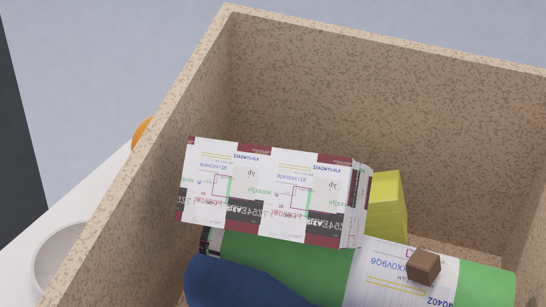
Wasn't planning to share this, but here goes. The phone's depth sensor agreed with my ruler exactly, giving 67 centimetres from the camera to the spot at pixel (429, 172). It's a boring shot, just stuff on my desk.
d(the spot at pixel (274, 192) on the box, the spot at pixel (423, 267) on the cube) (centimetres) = 11.7
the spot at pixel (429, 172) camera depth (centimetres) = 67
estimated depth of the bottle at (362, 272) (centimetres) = 52.8
